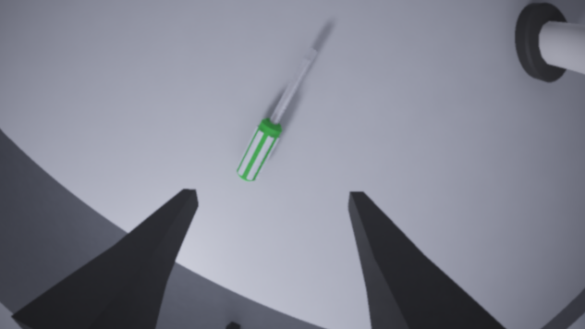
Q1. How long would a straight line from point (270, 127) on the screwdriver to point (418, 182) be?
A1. Around 170 millimetres.

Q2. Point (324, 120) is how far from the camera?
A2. Around 257 millimetres.

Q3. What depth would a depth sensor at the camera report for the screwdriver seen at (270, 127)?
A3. Around 239 millimetres.

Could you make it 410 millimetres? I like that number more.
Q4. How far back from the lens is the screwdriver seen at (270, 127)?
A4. Around 239 millimetres.

